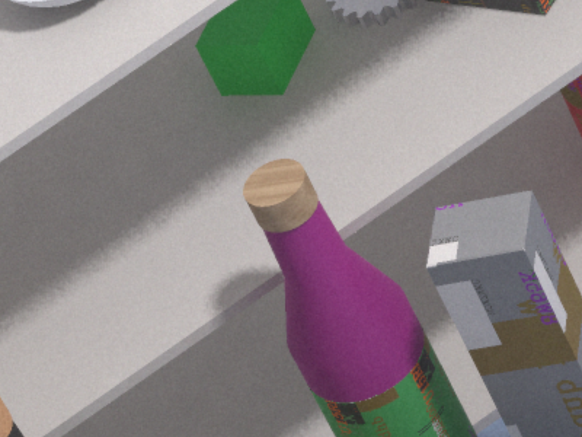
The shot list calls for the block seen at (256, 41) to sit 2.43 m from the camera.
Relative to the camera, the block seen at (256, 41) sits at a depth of 2.06 m.
